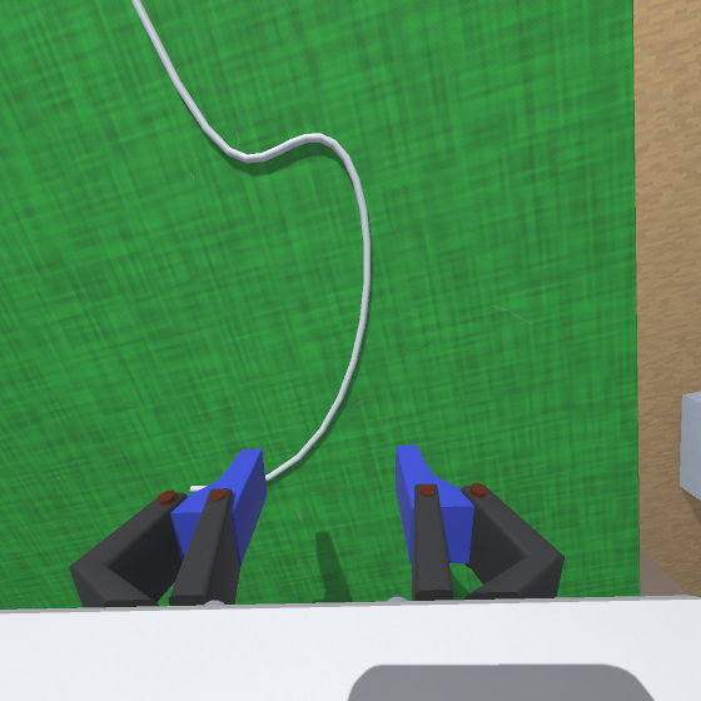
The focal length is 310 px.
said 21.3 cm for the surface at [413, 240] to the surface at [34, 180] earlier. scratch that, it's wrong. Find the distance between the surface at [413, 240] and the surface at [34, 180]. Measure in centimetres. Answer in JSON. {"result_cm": 16.5}
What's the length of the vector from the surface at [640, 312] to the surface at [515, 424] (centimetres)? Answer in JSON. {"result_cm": 128.8}
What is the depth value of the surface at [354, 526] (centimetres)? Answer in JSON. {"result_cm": 17.8}
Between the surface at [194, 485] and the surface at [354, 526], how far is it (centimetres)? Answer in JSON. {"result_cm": 9.3}
